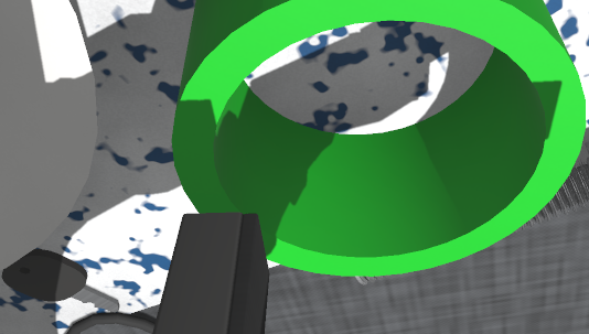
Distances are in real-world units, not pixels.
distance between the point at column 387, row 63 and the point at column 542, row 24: 70 mm
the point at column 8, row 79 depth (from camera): 185 mm
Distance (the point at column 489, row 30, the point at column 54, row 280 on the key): 201 mm
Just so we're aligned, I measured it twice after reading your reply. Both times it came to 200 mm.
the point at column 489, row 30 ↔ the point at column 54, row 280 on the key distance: 200 mm
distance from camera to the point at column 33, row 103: 187 mm
